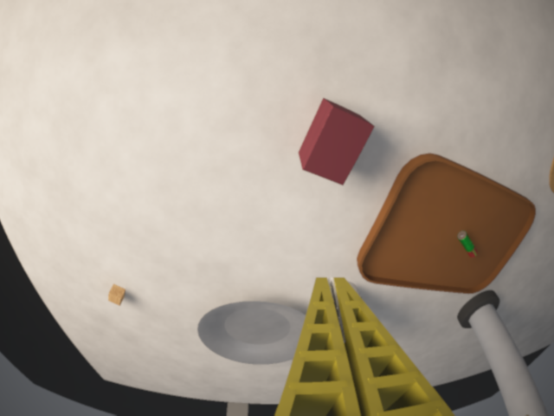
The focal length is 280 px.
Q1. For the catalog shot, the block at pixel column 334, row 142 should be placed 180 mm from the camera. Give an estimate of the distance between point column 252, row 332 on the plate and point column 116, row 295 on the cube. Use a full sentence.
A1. From point column 252, row 332 on the plate to point column 116, row 295 on the cube it is 213 mm.

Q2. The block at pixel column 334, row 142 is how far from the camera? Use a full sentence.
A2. The block at pixel column 334, row 142 sits 212 mm from the camera.

